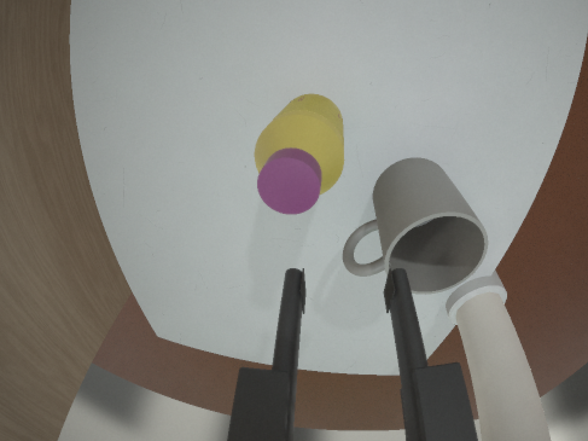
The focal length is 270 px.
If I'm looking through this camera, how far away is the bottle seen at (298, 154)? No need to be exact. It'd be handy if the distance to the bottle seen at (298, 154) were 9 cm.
The camera sees the bottle seen at (298, 154) at a depth of 12 cm.
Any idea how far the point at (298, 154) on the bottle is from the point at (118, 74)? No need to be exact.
The distance from the point at (298, 154) on the bottle to the point at (118, 74) is 23 cm.
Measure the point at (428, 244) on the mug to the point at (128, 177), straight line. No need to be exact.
The 3D distance between the point at (428, 244) on the mug and the point at (128, 177) comes to 33 cm.
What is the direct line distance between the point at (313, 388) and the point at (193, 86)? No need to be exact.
Going straight from the point at (313, 388) to the point at (193, 86) covers 266 cm.
